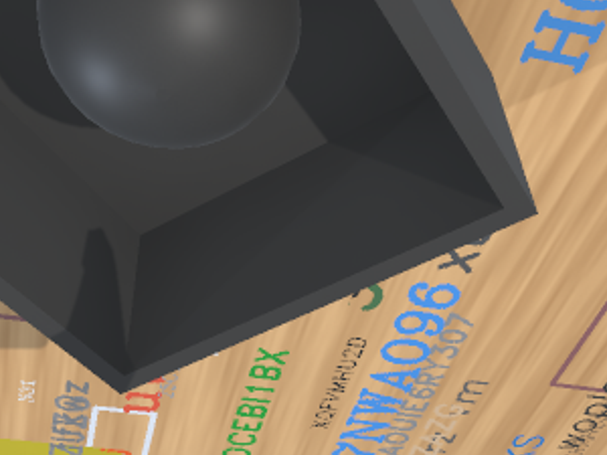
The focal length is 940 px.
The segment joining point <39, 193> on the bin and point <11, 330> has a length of 10.4cm.
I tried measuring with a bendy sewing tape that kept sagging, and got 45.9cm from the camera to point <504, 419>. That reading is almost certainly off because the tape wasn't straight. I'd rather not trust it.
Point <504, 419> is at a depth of 43.7cm.
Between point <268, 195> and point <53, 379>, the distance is 14.9cm.
